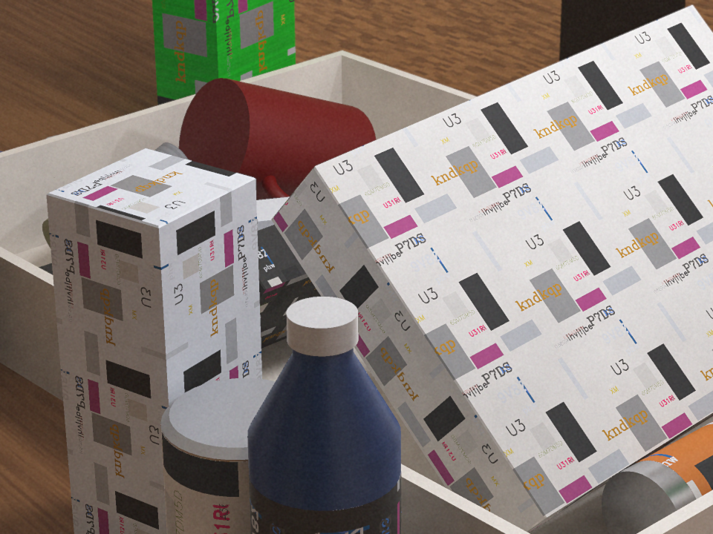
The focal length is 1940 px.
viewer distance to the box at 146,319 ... 0.901 meters.
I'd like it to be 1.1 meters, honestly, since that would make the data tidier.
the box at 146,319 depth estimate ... 0.901 meters.
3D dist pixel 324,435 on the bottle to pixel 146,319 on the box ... 0.136 meters.
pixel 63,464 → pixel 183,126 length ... 0.33 meters.
